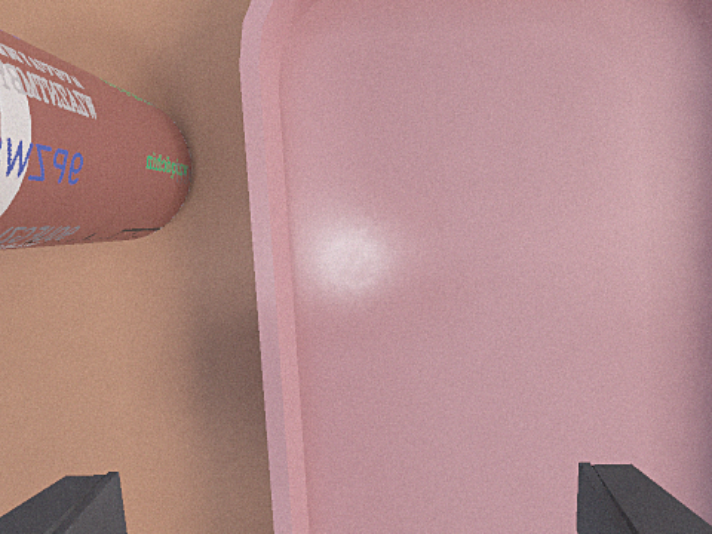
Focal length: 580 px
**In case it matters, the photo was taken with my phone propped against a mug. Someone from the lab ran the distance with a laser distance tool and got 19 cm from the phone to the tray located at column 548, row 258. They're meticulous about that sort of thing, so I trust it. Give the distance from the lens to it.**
19 cm

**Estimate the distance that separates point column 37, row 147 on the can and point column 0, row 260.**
11.2 cm

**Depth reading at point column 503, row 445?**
19.6 cm

